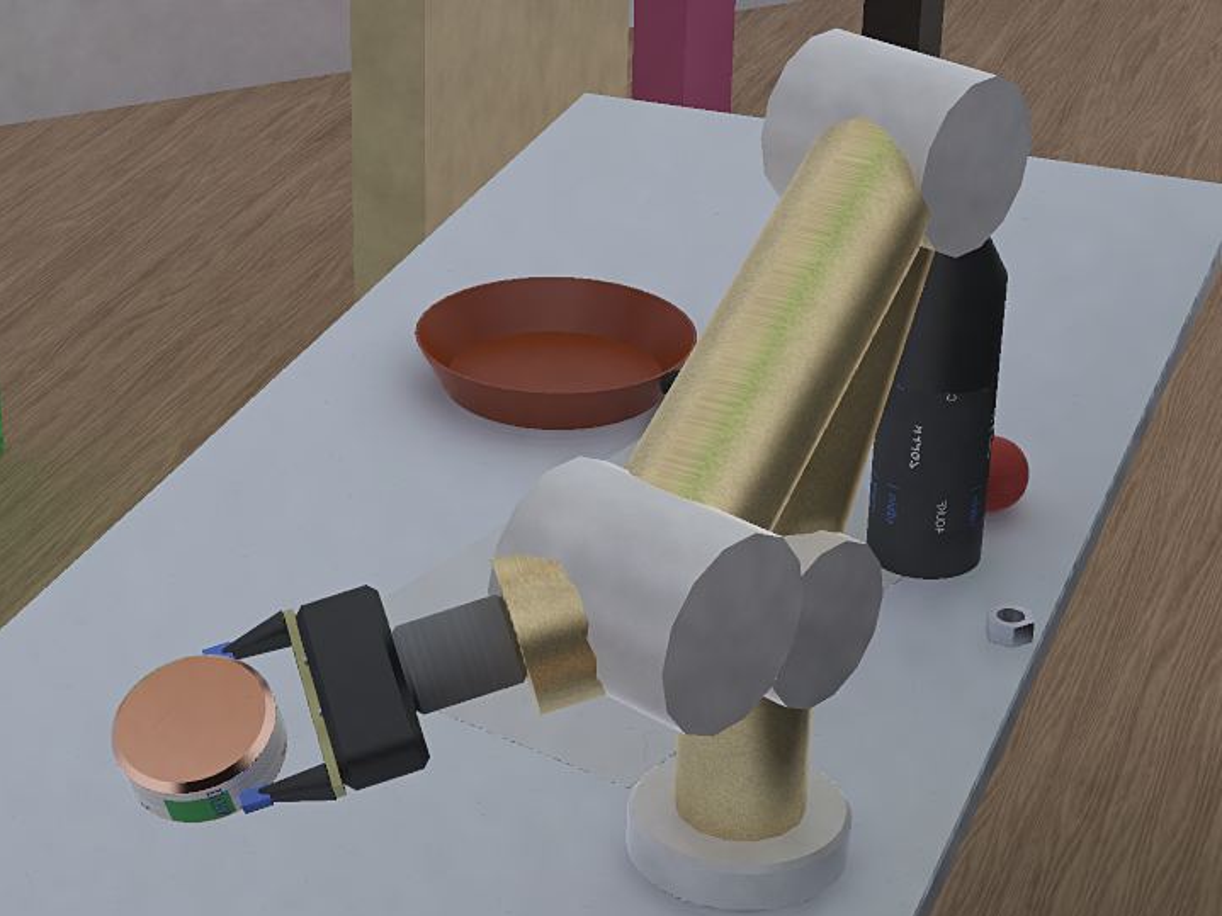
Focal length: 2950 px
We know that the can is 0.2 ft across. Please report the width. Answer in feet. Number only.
0.2
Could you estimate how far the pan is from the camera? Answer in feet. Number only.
6.2
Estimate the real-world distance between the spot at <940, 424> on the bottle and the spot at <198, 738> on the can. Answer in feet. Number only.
2
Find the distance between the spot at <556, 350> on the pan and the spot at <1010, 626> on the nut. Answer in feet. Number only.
1.4
